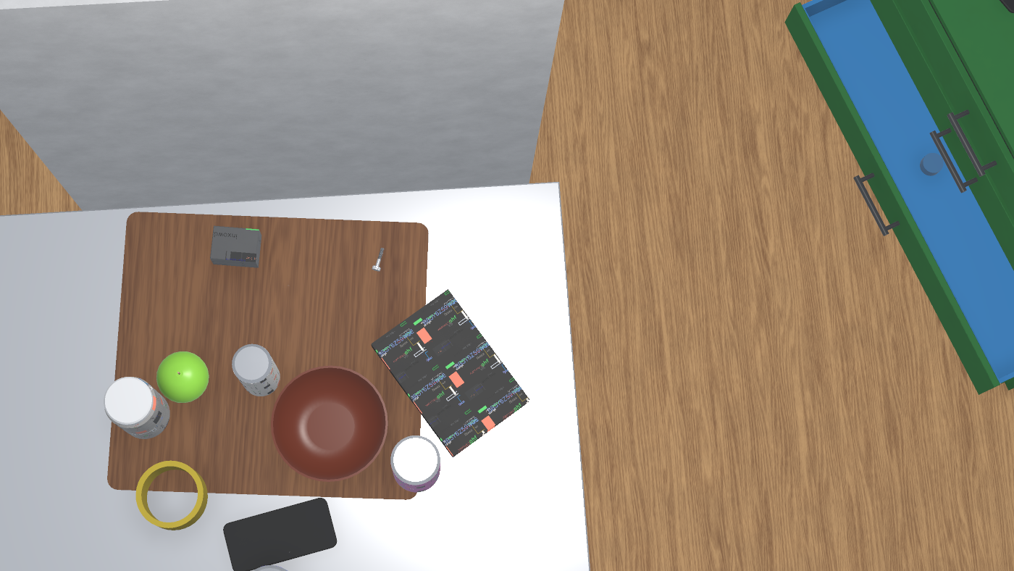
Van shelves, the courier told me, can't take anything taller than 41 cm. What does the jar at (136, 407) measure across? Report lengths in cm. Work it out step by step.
Distance from the camera ≈ 236.2 cm
Endpoints: (119, 426), (153, 389)
Apparent size = √((153 - 119)² + (426 - 389)²) = 50 px
Focal length ≈ 1800 px
True size = distance from the camera · apparent size / focal length = 236.2 · 50 / 1800 = 6.6 cm
